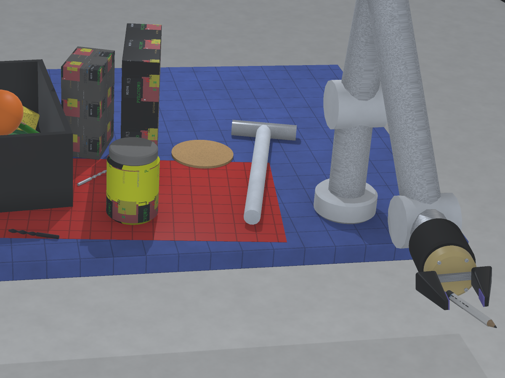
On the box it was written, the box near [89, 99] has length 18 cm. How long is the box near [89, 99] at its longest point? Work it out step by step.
True size ≈ 18.0 cm (your figure)
There's nothing to calculate: the length is 18.0 cm.
